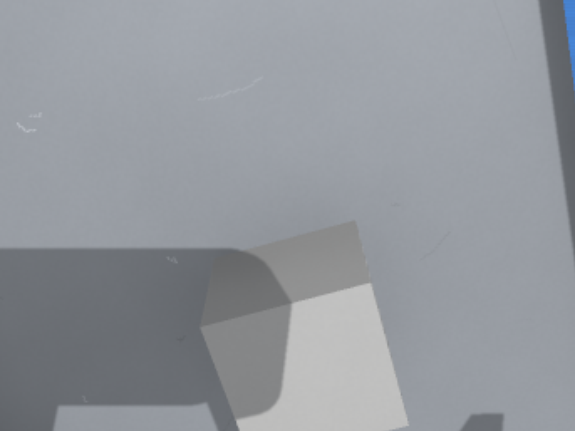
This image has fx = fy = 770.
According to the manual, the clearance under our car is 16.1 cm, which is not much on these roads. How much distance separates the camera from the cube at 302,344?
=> 11.7 cm
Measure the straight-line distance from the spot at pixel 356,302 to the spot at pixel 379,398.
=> 1.7 cm
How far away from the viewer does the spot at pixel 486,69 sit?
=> 12.9 cm
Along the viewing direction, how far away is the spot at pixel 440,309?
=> 14.4 cm
